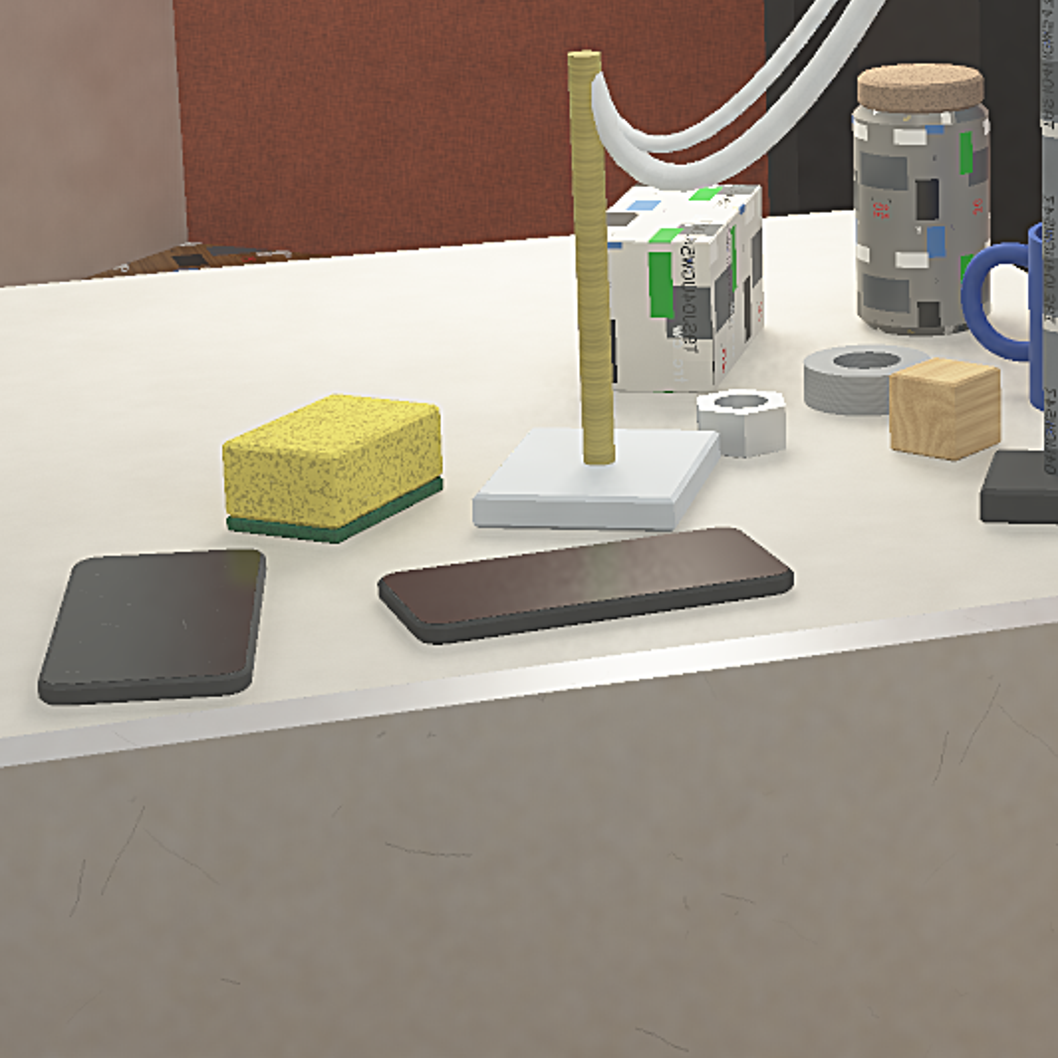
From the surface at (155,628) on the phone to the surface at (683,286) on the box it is 1.3 ft.
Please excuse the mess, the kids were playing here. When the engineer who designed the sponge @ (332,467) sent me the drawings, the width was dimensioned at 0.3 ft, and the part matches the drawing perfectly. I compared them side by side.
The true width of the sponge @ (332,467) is 0.3 ft.
